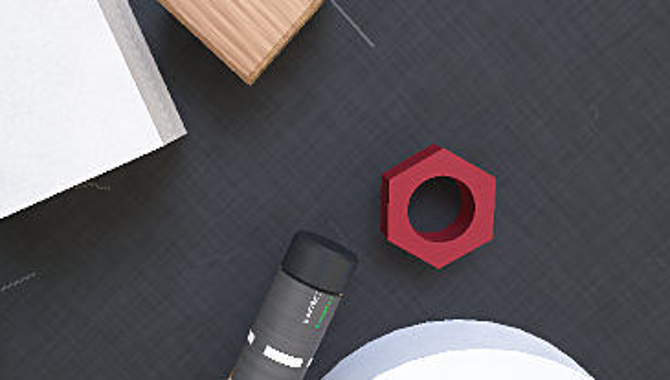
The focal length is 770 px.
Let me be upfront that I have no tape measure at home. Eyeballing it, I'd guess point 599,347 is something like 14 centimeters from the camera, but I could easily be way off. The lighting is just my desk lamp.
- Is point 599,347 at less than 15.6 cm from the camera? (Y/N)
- N
